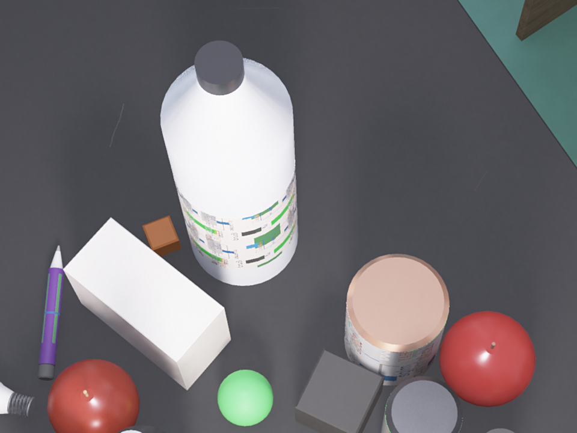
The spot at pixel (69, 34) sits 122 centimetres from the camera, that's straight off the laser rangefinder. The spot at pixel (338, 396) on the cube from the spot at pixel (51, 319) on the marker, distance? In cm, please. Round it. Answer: 24 centimetres
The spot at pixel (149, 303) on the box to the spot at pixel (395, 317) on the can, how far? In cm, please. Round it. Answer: 18 centimetres
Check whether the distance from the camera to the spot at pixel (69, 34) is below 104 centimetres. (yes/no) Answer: no
